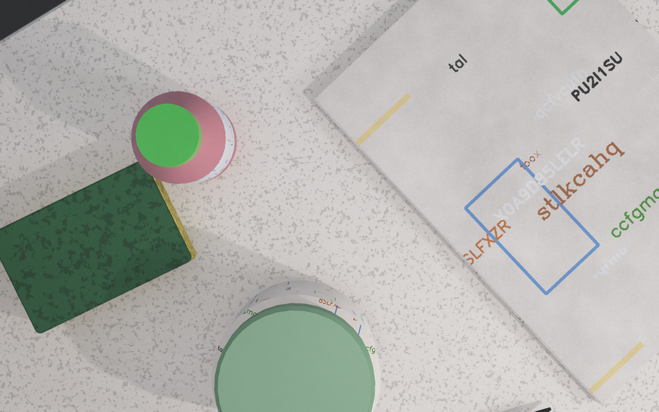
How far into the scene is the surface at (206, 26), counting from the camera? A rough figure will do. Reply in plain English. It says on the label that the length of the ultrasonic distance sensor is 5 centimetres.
The distance between the lens and the surface at (206, 26) is 59 centimetres.
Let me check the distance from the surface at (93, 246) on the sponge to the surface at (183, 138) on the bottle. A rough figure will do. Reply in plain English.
Measured point to point, the surface at (93, 246) on the sponge and the surface at (183, 138) on the bottle are 11 centimetres apart.
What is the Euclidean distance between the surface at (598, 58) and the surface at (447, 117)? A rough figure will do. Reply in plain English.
The surface at (598, 58) and the surface at (447, 117) are 9 centimetres apart.
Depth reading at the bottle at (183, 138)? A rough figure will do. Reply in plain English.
The range from the camera to the bottle at (183, 138) is 49 centimetres.
